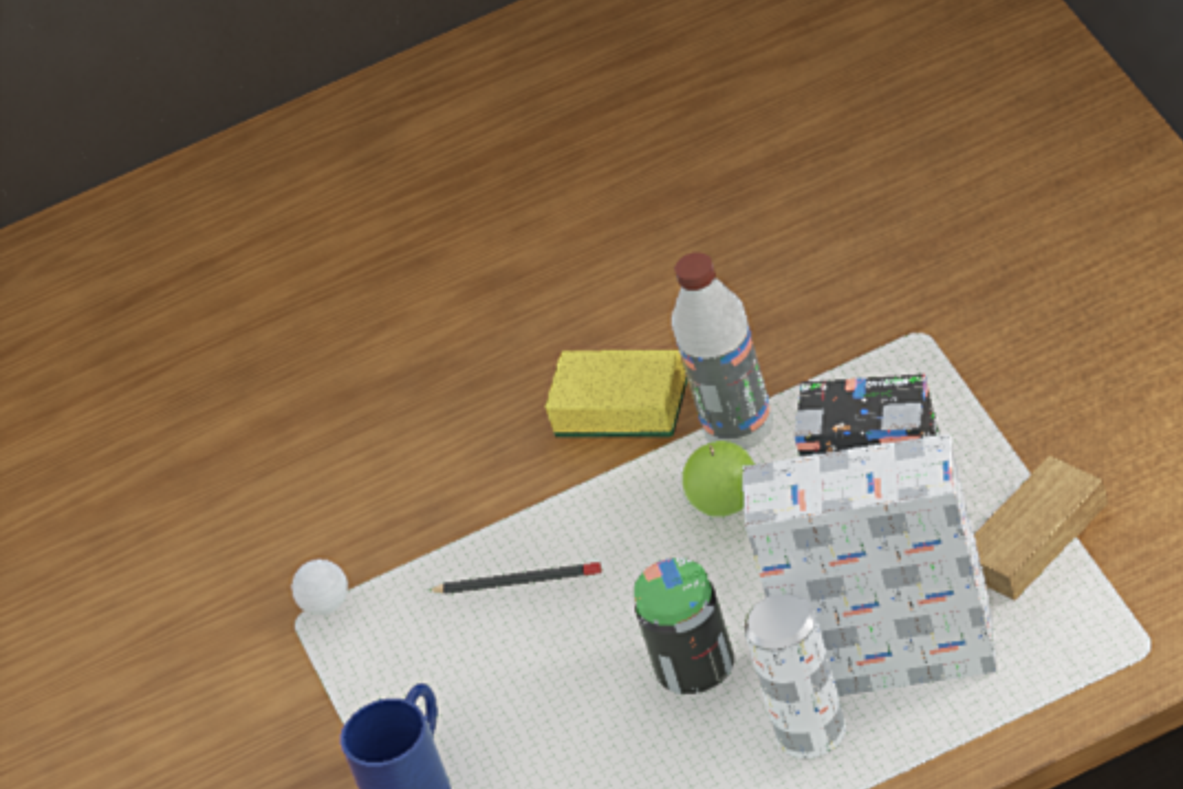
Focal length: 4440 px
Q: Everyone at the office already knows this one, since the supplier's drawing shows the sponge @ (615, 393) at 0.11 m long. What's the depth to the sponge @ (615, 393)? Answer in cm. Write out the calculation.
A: Actual size = 11.0 cm (from the question)
Endpoints: (549, 394), (684, 394)
Size in the image = 684 - 549 = 135 px
Distance from the camera = focal length × actual size / size in the image = 4440 × 11.0 / 135 = 361.8 cm
